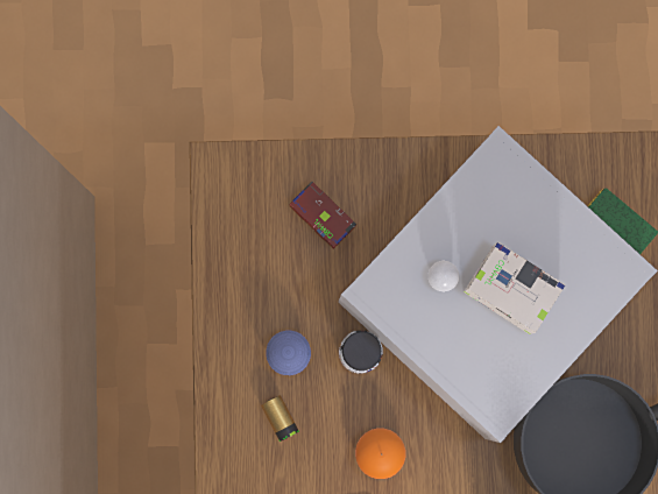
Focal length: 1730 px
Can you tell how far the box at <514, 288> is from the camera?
2.34 m
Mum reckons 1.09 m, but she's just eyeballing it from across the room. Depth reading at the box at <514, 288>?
2.34 m
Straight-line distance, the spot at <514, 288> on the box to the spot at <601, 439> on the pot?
0.37 m
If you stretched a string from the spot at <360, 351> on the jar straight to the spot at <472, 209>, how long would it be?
0.27 m
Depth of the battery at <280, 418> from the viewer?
2.55 m
